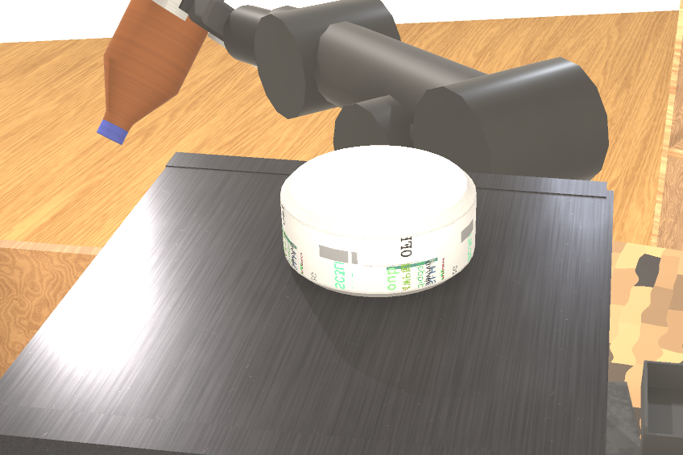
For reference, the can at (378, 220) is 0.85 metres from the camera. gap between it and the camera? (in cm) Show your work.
Distance ~ 85.0 cm (as stated)
There's nothing to calculate: the depth is 85.0 cm.
